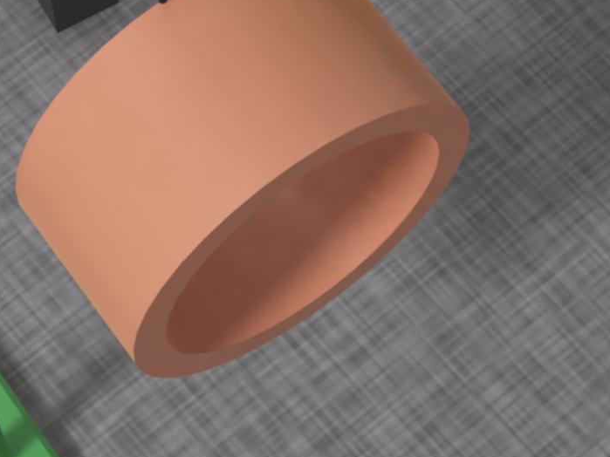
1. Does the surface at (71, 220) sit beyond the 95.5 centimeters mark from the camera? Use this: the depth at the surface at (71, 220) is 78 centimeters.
no
